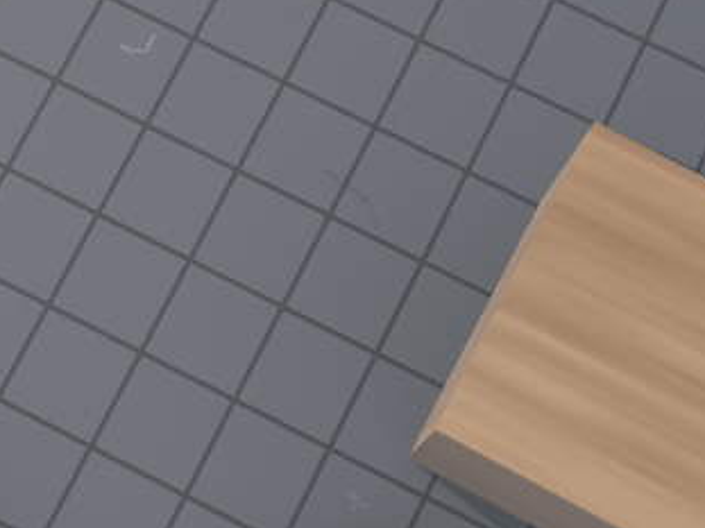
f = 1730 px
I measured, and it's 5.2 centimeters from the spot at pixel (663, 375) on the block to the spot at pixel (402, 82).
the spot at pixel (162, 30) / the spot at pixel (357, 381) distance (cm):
4.4
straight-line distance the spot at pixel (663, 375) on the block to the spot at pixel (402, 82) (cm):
5.2
